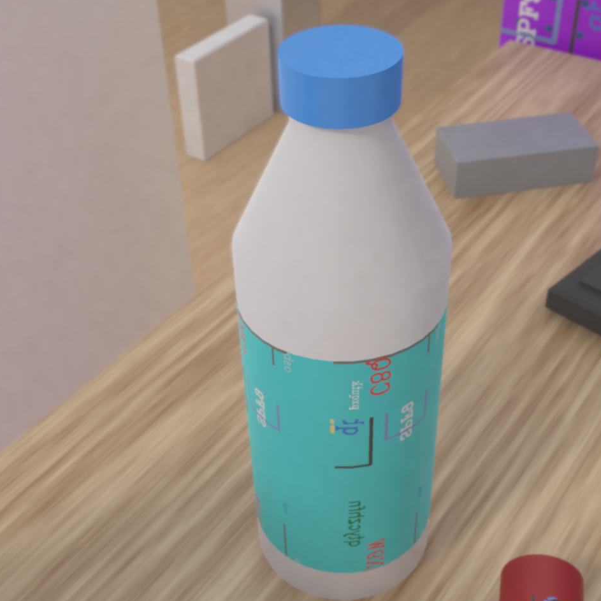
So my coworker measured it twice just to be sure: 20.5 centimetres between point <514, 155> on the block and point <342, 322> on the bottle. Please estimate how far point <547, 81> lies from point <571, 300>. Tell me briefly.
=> It comes to 17.4 centimetres.
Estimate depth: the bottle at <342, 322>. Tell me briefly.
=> That's 17.4 centimetres.
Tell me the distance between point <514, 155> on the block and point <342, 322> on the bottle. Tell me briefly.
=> I get 20.5 centimetres.
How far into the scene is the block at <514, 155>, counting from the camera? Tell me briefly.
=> It's 35.6 centimetres away.
